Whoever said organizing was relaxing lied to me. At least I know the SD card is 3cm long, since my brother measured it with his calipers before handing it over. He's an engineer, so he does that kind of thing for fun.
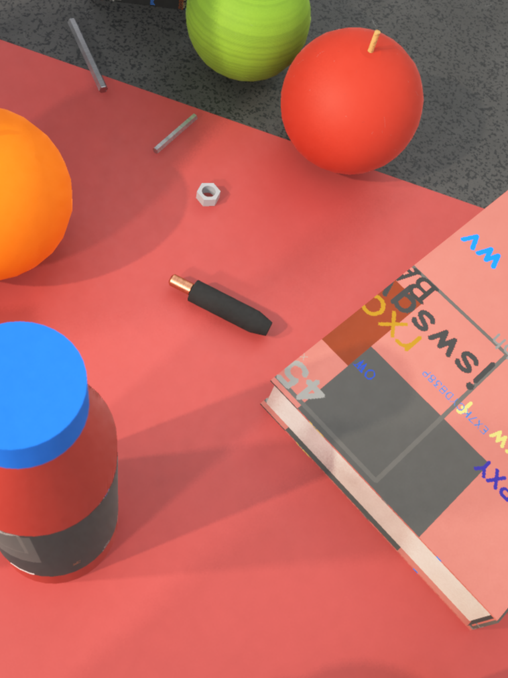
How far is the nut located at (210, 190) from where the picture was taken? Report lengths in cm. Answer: 34.8
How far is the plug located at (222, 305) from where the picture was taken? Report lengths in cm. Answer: 31.2
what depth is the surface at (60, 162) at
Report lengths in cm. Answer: 28.7
